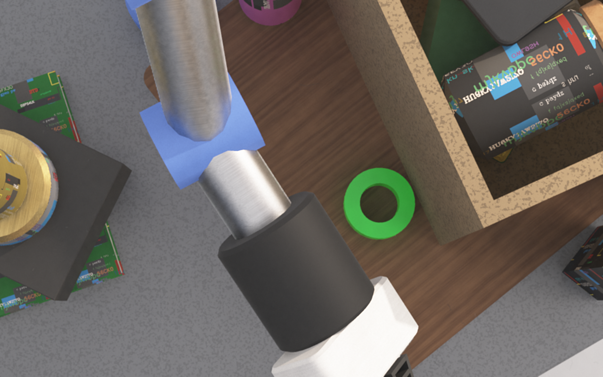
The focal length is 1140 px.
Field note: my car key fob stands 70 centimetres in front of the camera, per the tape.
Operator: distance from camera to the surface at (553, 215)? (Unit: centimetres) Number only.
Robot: 93.1
